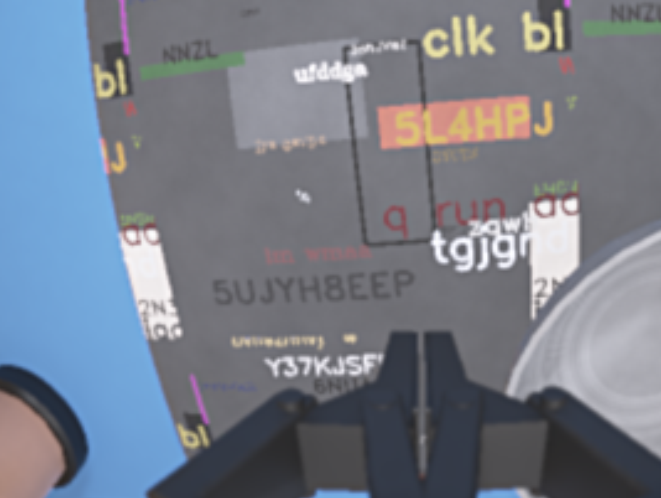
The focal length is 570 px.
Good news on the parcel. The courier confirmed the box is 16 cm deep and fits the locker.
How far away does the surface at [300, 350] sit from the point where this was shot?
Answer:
29.2 cm
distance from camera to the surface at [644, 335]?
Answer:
25.5 cm
